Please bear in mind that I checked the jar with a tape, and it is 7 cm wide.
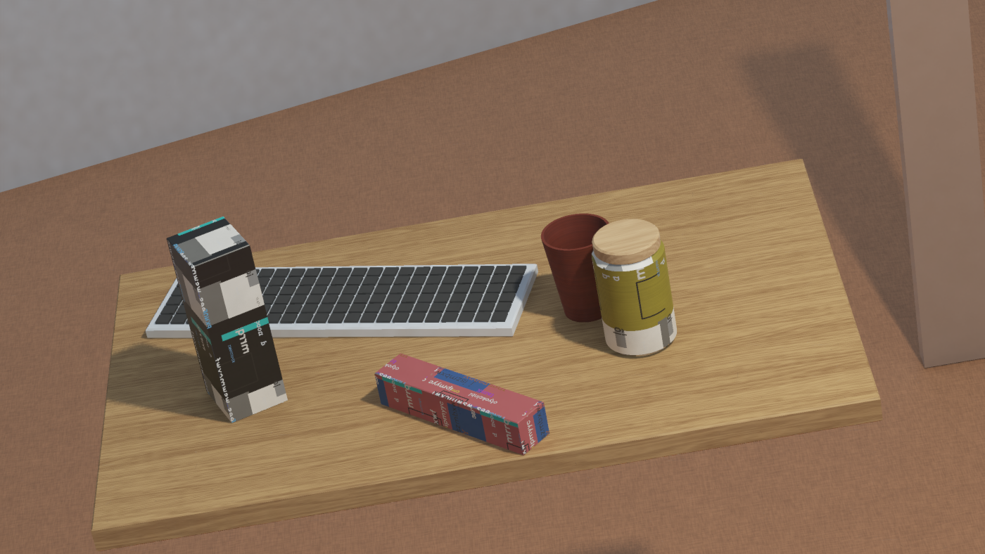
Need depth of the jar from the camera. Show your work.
Actual size = 7.0 cm (from the question)
Opposite edges: (598, 293), (669, 281)
Apparent size = √((669 - 598)² + (293 - 281)²) = 72 px
Focal length ≈ 2720 px
Distance from the camera = focal length · actual size / apparent size = 2720 · 7.0 / 72 = 264.4 cm
